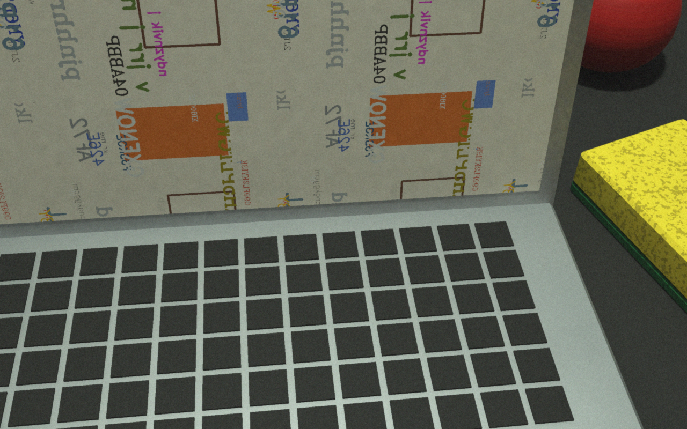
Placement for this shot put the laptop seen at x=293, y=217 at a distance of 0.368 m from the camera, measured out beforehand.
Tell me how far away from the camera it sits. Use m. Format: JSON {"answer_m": 0.368}
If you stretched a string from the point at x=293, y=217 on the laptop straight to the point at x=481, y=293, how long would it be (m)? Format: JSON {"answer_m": 0.092}
